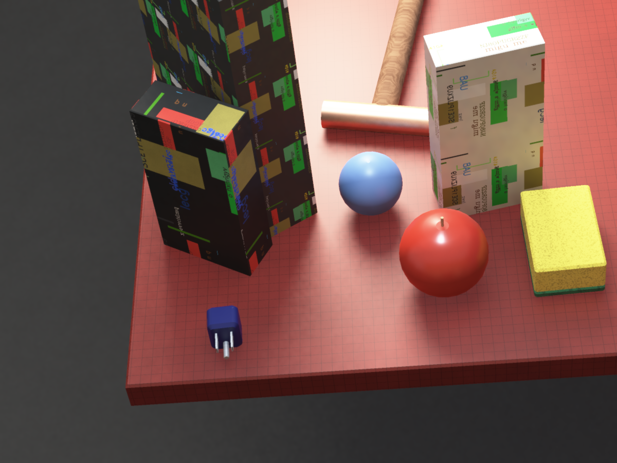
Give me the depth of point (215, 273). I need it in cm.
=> About 137 cm.
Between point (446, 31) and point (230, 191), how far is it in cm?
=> It's about 22 cm.
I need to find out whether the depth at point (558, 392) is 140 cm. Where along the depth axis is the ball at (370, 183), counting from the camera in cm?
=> Looks like 136 cm.
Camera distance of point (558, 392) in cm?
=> Roughly 233 cm.
